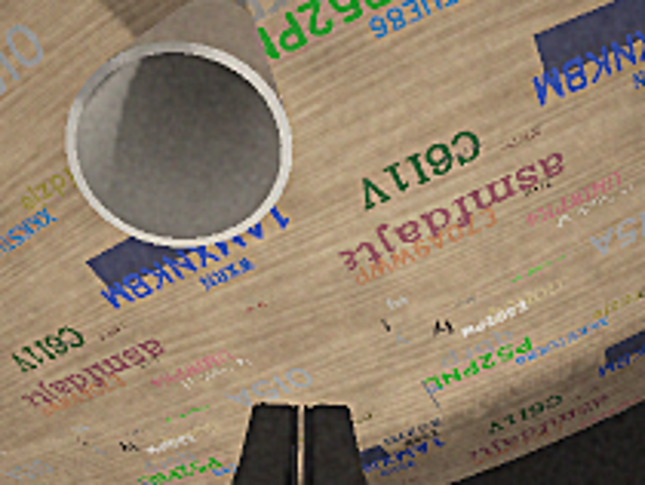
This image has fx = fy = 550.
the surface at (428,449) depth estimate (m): 0.454
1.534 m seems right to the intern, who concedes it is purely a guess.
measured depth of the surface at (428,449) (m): 0.454
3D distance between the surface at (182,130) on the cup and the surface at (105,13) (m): 0.072
